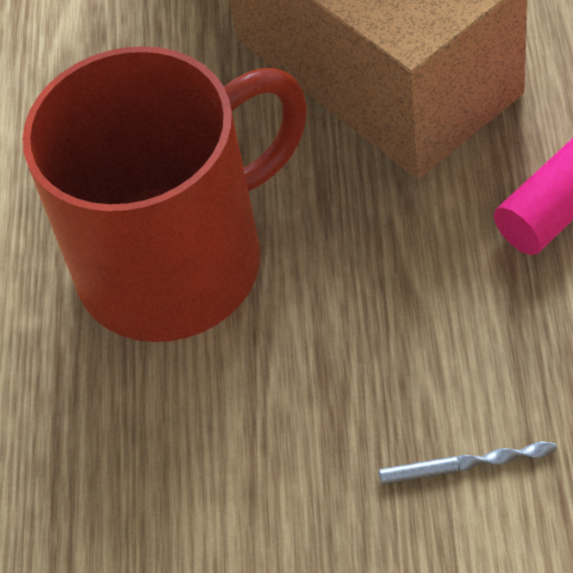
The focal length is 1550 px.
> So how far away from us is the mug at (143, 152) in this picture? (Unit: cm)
65.7
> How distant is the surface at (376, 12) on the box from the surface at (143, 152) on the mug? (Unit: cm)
11.6
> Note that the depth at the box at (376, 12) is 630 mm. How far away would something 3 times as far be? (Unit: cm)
189
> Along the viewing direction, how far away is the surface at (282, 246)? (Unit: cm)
65.8
